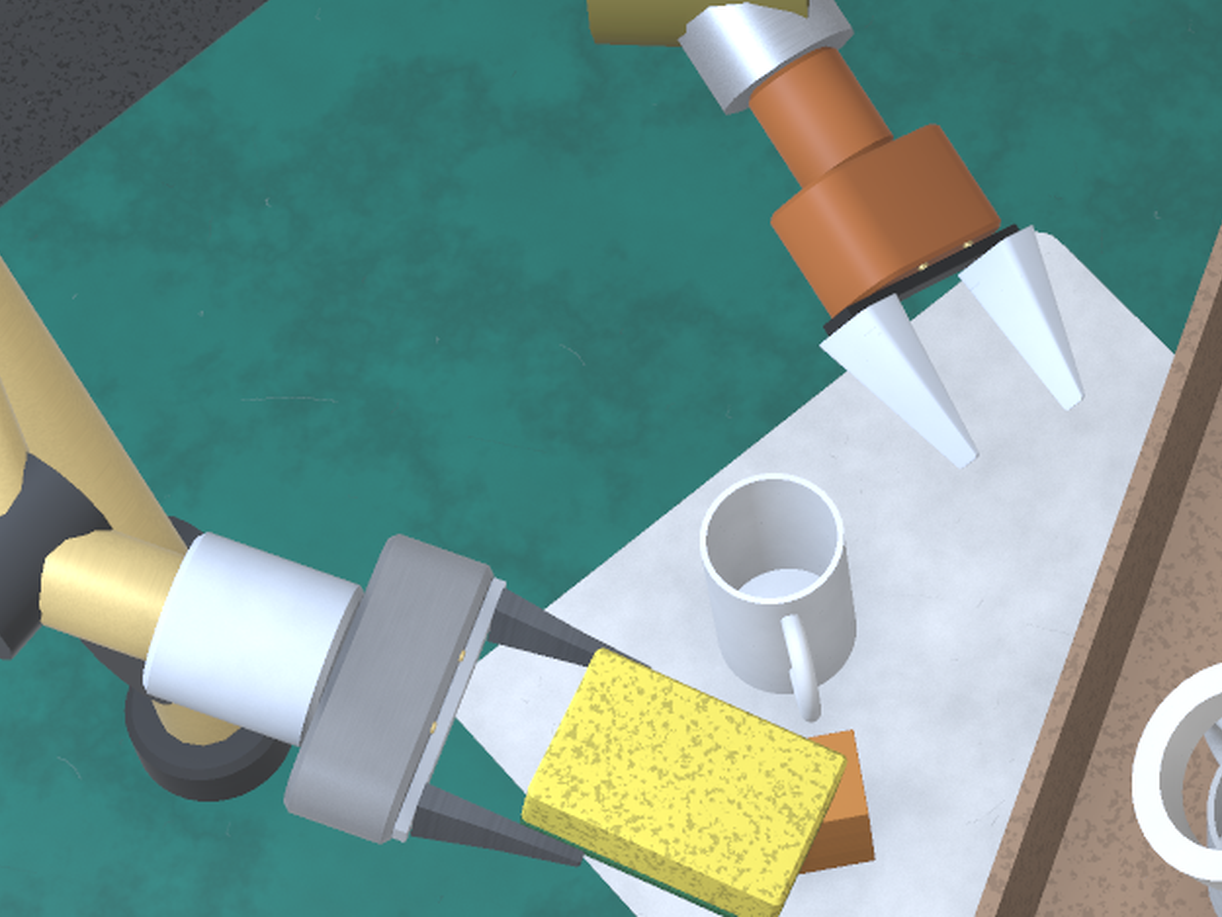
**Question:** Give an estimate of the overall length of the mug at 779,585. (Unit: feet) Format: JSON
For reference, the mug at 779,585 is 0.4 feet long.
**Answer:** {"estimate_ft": 0.4}

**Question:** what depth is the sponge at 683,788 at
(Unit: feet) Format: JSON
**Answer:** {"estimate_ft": 7.8}

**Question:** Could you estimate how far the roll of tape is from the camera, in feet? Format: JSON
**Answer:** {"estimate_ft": 8.9}

